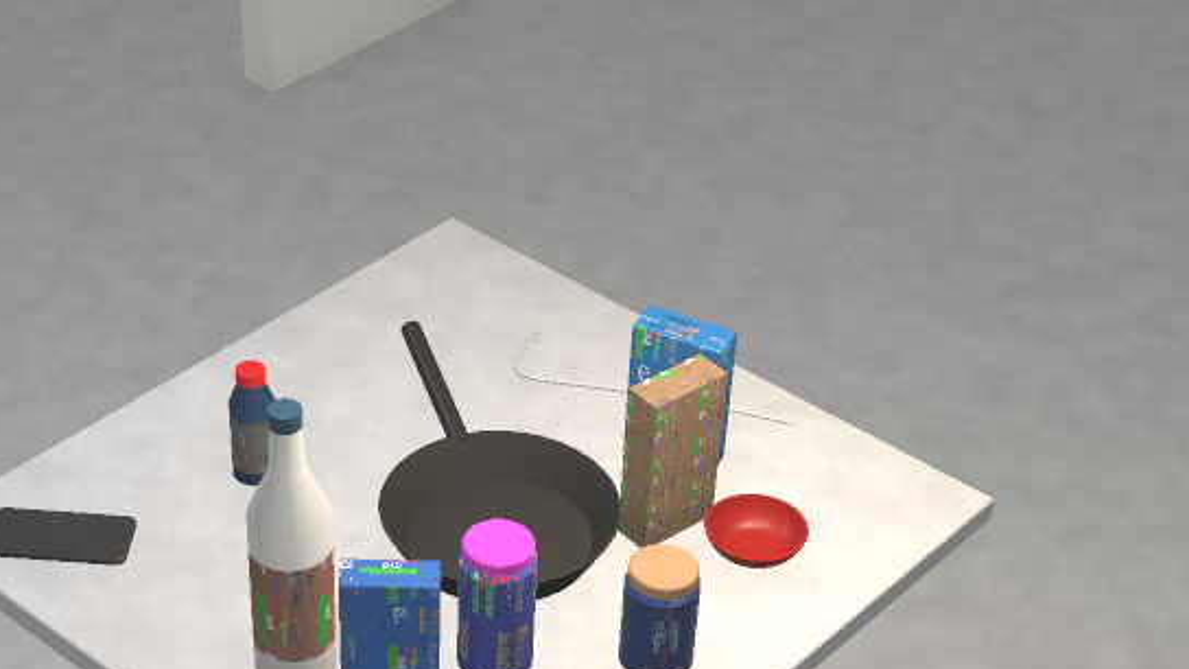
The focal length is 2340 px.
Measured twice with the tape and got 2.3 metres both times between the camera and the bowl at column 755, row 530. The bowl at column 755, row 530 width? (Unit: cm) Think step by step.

Distance from the camera = 230.0 cm (as stated)
Edge pixels: (704, 531), (807, 531)
Apparent size = 807 - 704 = 103 px
True size = distance from the camera * apparent size / focal length = 230.0 * 103 / 2340 = 10.1 cm
